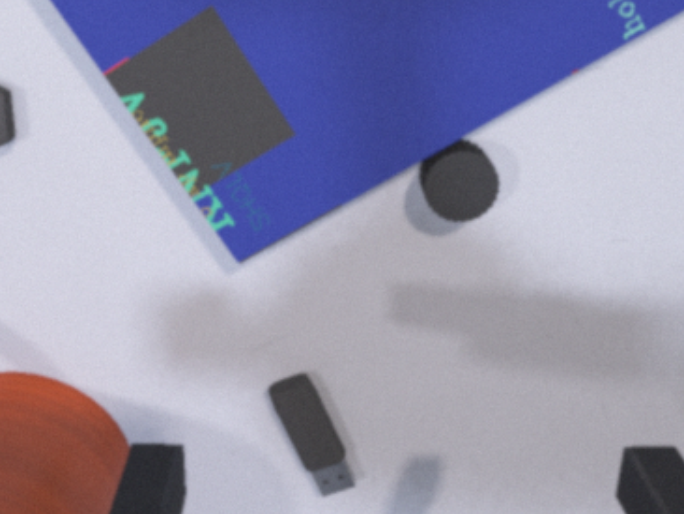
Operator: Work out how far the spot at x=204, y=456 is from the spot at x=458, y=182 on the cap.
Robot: About 12.8 centimetres.
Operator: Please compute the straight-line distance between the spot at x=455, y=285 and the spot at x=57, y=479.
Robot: About 12.8 centimetres.
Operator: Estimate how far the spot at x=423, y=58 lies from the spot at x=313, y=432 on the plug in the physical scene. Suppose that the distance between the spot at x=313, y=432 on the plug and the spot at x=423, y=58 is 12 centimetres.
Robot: 12 centimetres.
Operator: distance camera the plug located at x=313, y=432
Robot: About 25.4 centimetres.
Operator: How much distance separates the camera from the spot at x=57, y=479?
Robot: About 22.2 centimetres.
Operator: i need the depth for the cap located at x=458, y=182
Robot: About 21.6 centimetres.
